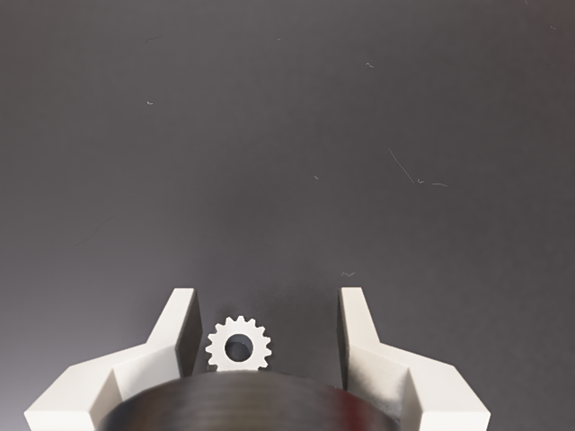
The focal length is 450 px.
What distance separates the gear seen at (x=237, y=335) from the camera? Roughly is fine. 8 inches or so.
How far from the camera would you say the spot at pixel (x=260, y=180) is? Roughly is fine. 11 inches or so.
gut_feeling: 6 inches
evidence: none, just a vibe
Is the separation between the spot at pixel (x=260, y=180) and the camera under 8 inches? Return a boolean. False
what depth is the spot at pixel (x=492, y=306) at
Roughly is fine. Maybe 10 inches.
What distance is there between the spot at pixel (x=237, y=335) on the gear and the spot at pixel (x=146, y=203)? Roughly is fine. About 4 inches, straight-line.
